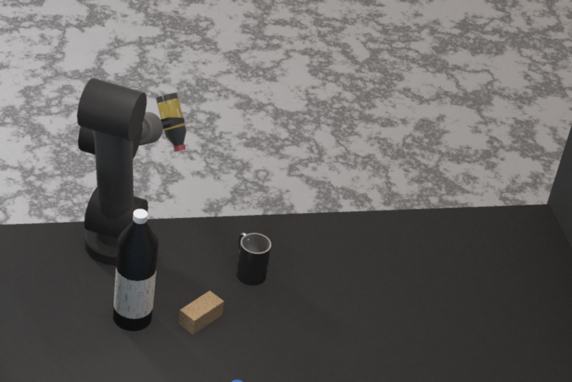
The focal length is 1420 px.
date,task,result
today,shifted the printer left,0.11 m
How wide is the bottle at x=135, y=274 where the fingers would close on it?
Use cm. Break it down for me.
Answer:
Distance ≈ 310.4 cm
Edges: (116, 268), (155, 271)
Size in pixels = √((155 − 116)² + (271 − 268)²) = 39 px
True size = distance × size in pixels / focal length = 310.4 × 39 / 1420 = 8.5 cm
